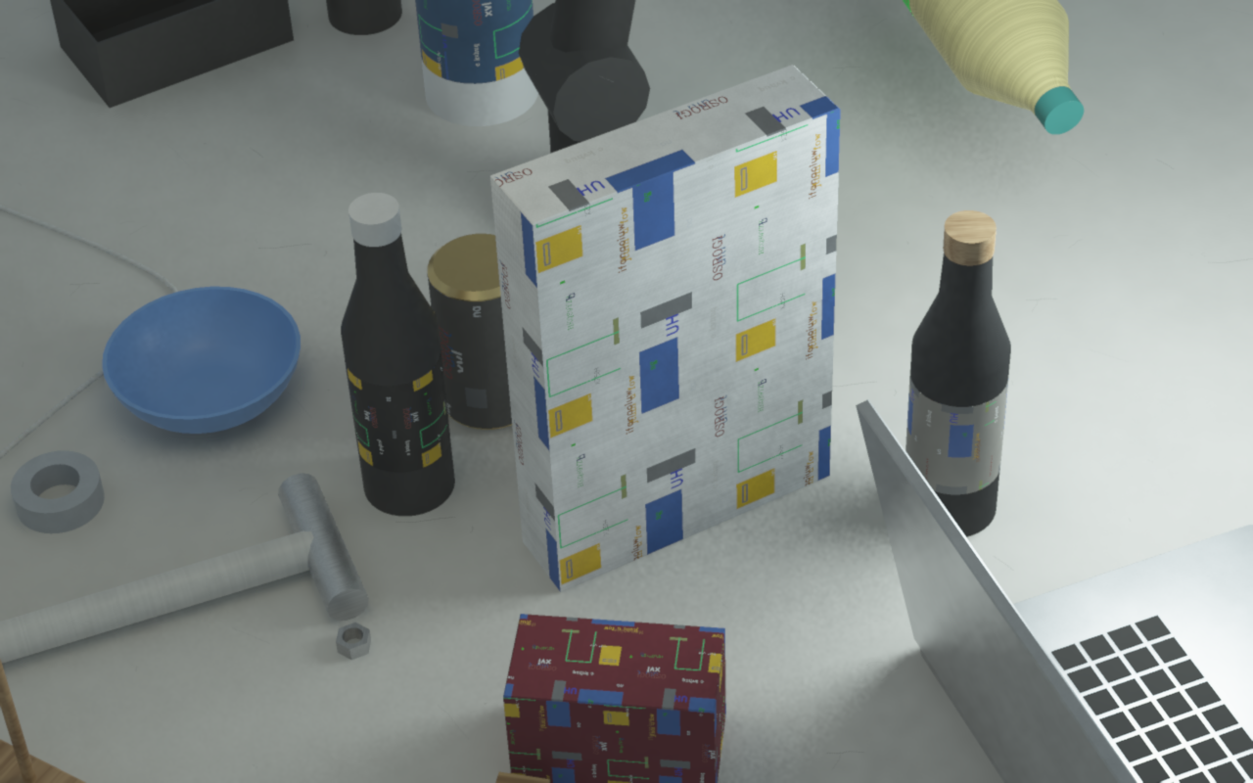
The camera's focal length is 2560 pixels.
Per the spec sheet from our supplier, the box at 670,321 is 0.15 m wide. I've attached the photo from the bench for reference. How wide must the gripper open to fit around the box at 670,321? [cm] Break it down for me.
Real size = 15.0 cm (your figure)
There's nothing to calculate: the width is 15.0 cm.
